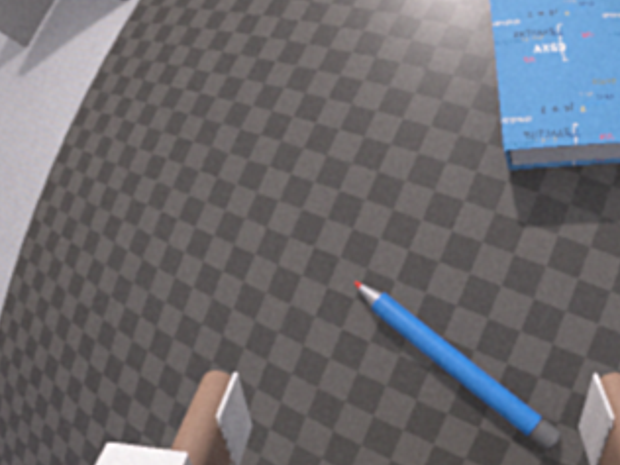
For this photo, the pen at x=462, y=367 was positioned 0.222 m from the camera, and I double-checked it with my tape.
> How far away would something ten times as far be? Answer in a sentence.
It works out to 2.22 m.
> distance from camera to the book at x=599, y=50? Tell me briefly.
0.214 m.
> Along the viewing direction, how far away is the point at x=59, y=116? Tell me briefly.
Depth: 1.885 m.
